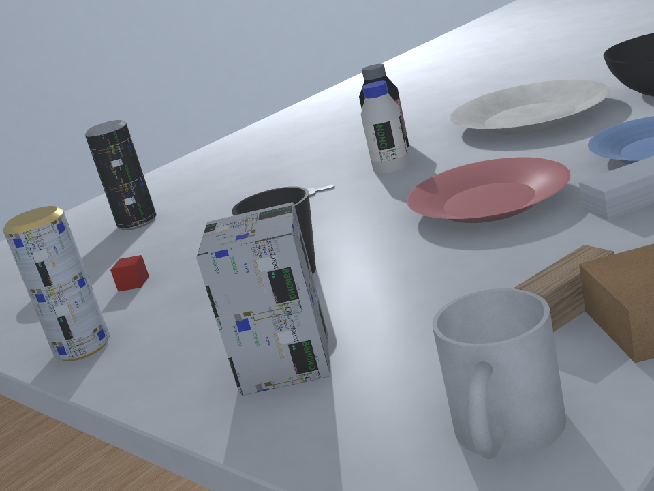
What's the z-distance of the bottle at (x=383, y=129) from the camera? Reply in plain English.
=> About 103.2 cm from the camera.
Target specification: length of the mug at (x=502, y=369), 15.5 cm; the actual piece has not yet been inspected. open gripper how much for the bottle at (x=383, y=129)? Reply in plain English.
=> Probably around 4.8 cm.
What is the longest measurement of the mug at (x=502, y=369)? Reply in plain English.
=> Roughly 10.3 cm at its longest.
